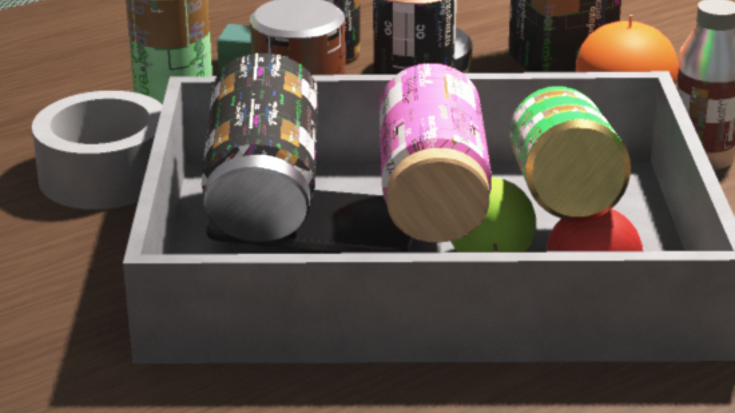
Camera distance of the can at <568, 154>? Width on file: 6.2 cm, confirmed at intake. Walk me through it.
Physical span ≈ 6.2 cm (as stated)
Endpoints: (522, 176), (612, 131)
Span in the image = √((612 − 522)² + (176 − 131)²) = 101 px
Focal length ≈ 1460 px
Depth = focal length × physical span ÷ span in the image = 1460 × 6.2 ÷ 101 = 89.6 cm
